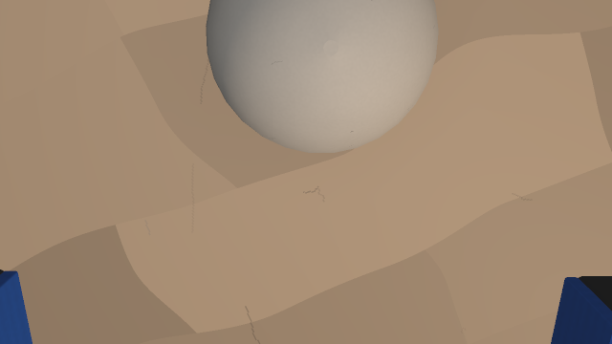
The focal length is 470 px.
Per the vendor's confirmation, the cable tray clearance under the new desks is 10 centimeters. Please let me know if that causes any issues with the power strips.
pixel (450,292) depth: 20.6 centimeters
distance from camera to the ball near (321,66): 10.9 centimeters
